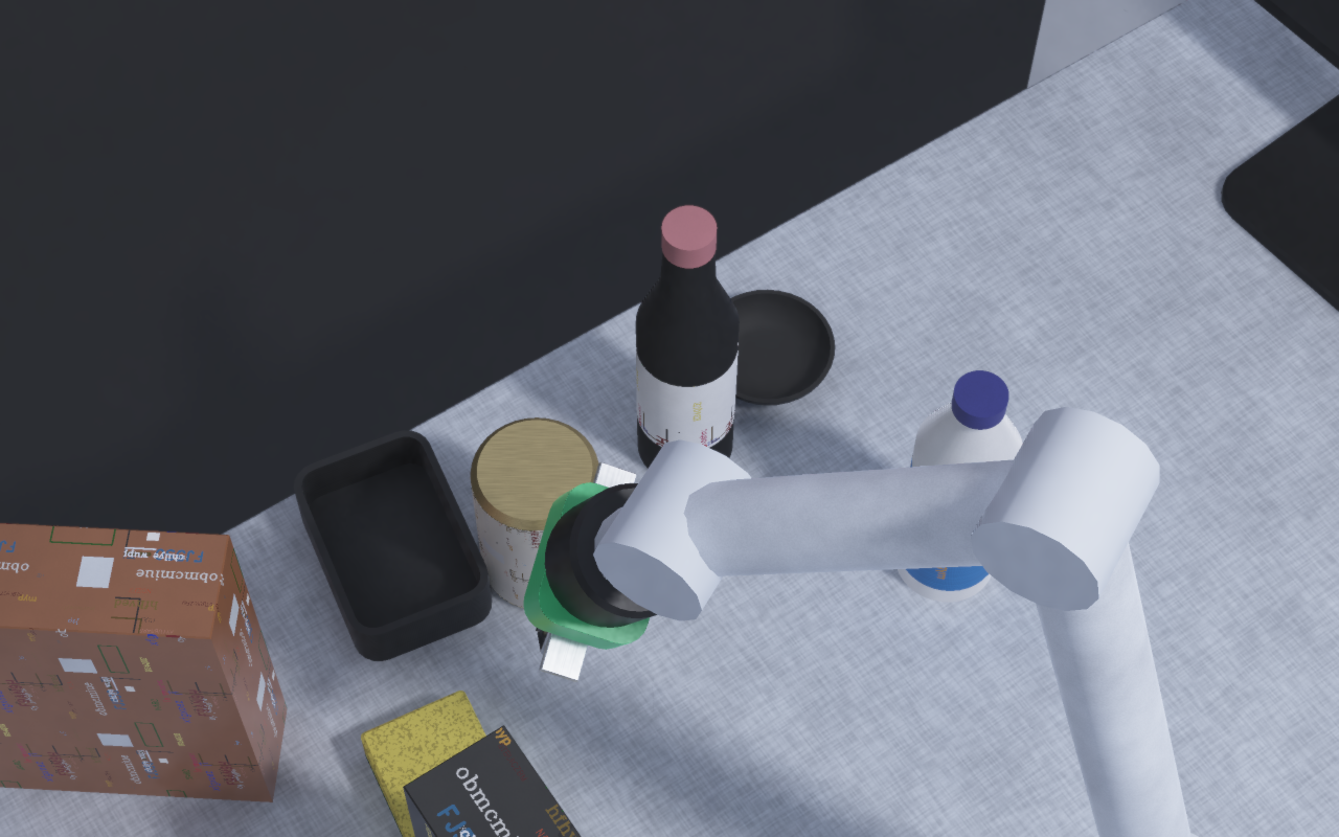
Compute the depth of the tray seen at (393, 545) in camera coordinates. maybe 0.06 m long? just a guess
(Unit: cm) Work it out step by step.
Physical span ≈ 13.1 cm
Endpoints: (354, 448), (435, 641)
Span in the image = √((435 − 354)² + (641 − 448)²) = 209 px
Focal length ≈ 2330 px
Distance from the camera = focal length × physical span ÷ span in the image = 2330 × 13.1 ÷ 209 = 146.0 cm
